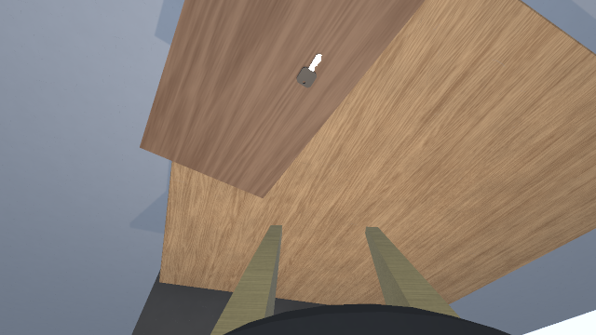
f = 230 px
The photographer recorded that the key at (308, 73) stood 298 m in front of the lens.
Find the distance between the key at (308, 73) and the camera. I think there's been a mix-up: it looks like 298 millimeters, not 298 m.
